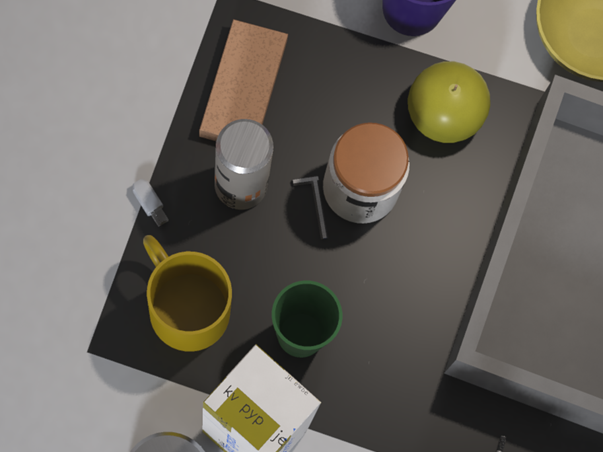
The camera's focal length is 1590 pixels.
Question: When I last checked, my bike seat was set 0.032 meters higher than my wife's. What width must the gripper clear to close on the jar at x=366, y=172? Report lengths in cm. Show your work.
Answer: Distance ≈ 149.5 cm
Opposite edges: (330, 156), (401, 188)
Span in the image = √((401 - 330)² + (188 - 156)²) = 78 px
Physical span = distance · span in the image / focal length = 149.5 · 78 / 1590 = 7.3 cm
